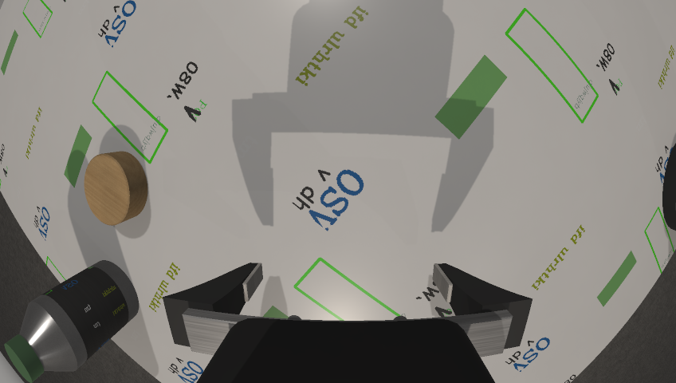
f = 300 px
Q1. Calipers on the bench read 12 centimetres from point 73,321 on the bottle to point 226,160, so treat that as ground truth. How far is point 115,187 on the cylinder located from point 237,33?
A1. About 10 centimetres.

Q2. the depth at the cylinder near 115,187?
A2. About 12 centimetres.

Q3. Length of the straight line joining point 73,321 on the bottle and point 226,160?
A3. 12 centimetres.

